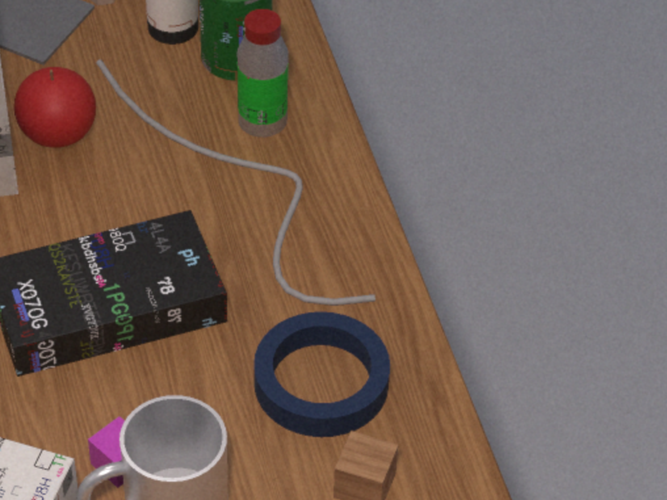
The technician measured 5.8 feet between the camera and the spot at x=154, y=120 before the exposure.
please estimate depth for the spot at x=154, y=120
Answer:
You said it's 5.8 feet.
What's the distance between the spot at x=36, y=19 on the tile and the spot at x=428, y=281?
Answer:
Straight line: 3.2 feet.
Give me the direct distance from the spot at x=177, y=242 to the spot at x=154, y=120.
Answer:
It comes to 0.6 feet.
